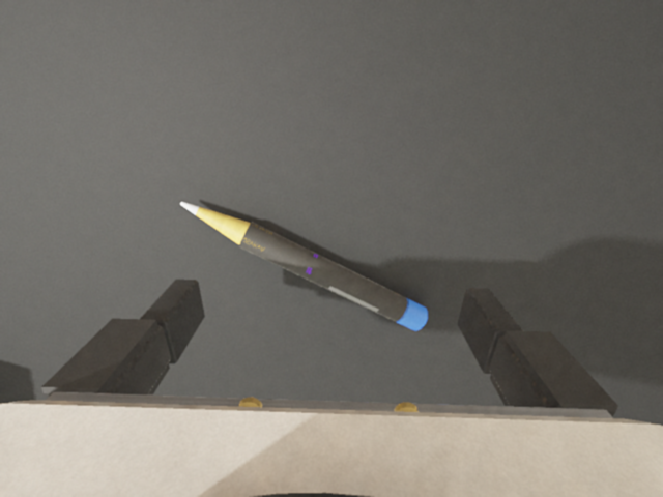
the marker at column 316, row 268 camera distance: 0.149 m
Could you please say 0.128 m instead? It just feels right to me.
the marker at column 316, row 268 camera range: 0.149 m
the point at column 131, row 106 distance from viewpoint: 0.134 m
